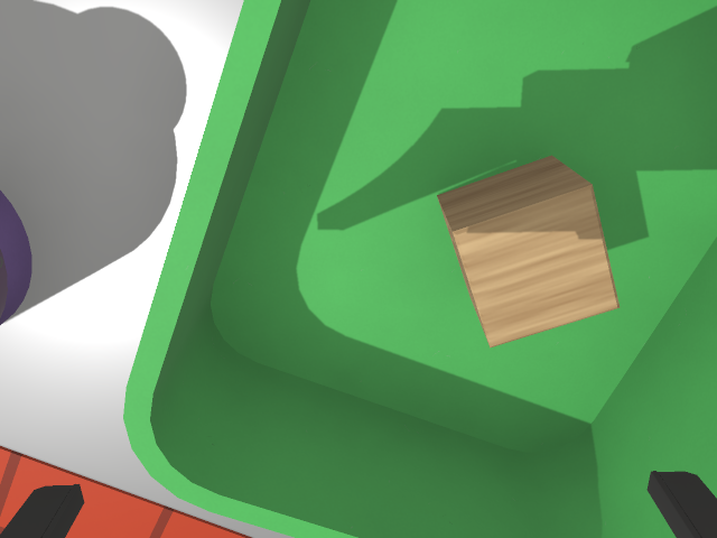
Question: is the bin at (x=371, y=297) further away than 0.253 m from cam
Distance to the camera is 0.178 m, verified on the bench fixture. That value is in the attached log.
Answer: no

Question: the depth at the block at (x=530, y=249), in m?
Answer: 0.138

